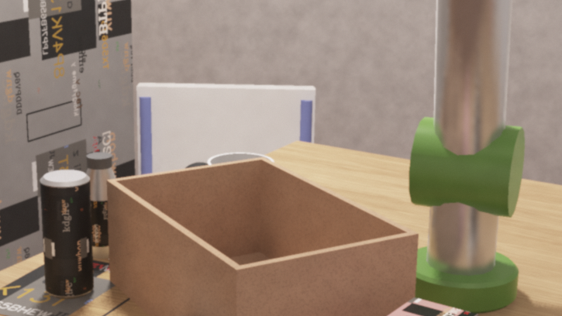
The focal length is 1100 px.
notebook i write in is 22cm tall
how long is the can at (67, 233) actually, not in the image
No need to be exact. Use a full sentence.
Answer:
Along its longest axis, the can at (67, 233) measures 14cm.
